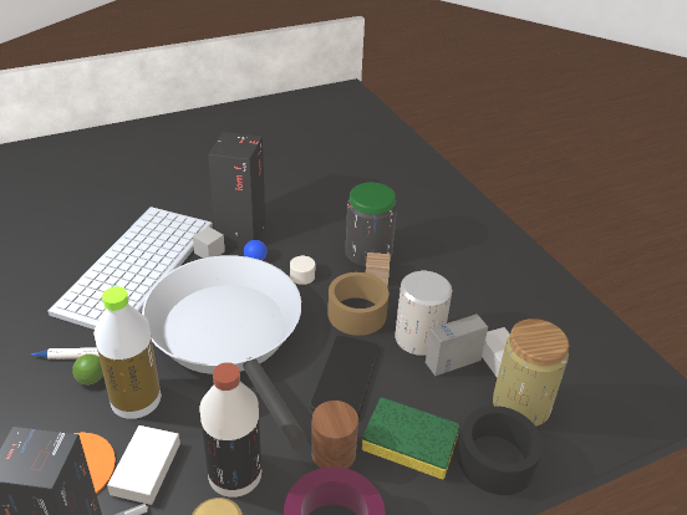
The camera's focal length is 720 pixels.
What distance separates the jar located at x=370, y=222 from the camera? About 117.9 cm
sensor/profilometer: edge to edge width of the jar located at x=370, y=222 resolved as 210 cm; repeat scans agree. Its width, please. I think there's been a mix-up: it looks like 7.8 cm, not 210 cm.
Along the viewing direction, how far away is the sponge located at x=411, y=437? About 92.9 cm
